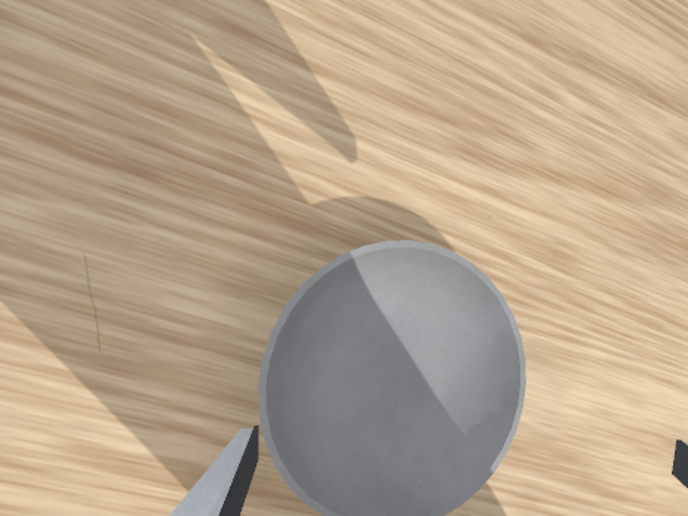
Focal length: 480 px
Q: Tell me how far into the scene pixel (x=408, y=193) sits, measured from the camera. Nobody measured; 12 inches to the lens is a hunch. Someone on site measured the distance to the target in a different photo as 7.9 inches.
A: approx. 9.4 inches
